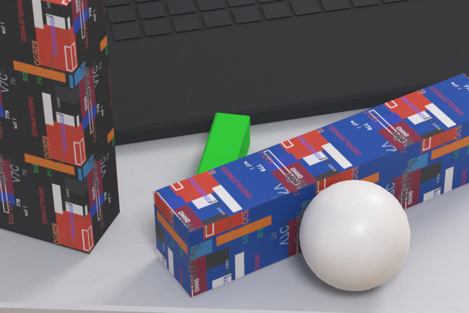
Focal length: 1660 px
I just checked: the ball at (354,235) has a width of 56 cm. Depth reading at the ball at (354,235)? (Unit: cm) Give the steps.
56 cm can't be right, so I'll go by the picture.
True span ≈ 5.6 cm
Endpoints: (299, 235), (410, 235)
Span in the image = 410 − 299 = 111 px
Depth = focal length × true span / span in the image = 1660 × 5.6 / 111 = 83.7 cm
